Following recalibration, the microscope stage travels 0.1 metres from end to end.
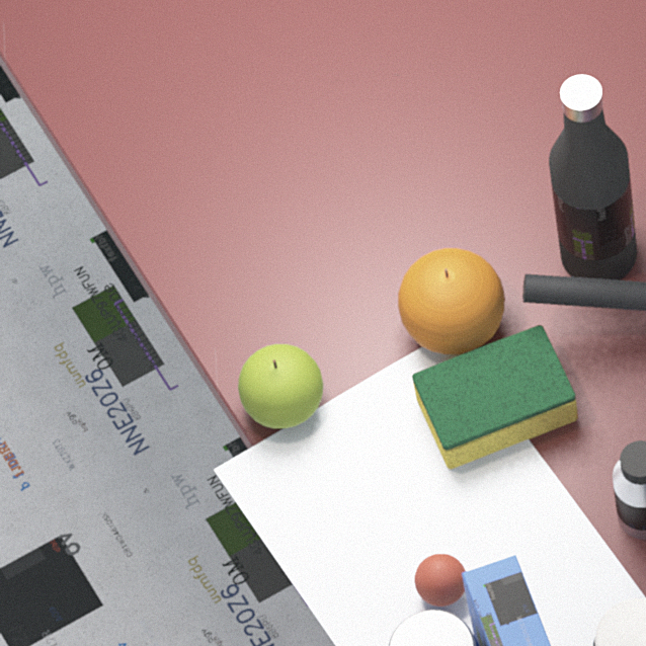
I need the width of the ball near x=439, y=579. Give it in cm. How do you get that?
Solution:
Distance ~ 311.0 cm
Opposite edges: (414, 579), (462, 579)
Size in the image = 462 - 414 = 48 px
Focal length ~ 4200 px
Actual size = distance * size in the image / focal length = 311.0 * 48 / 4200 = 3.6 cm
